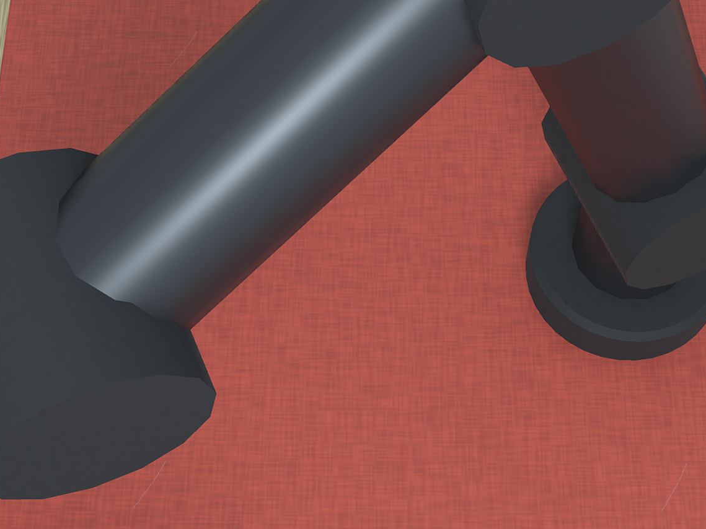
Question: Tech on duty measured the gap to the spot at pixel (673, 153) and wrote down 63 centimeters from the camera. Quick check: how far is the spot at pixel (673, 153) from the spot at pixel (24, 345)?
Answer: Approximately 30.9 centimeters

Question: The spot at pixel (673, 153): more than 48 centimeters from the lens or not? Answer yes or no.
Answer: Yes

